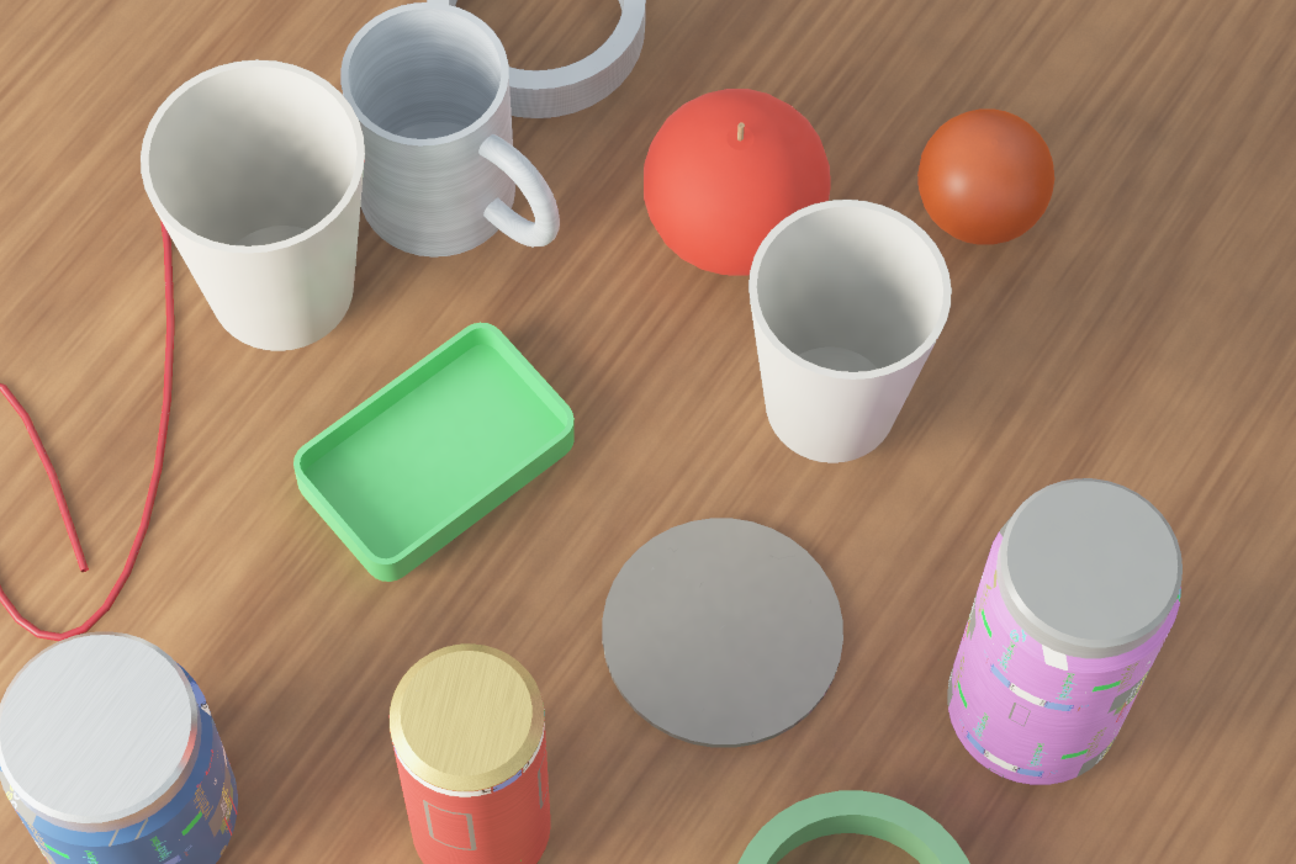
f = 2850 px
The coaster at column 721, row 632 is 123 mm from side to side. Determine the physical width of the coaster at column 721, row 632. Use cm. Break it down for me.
Real size = 12.3 cm (from the question)
There's nothing to calculate: the width is 12.3 cm.
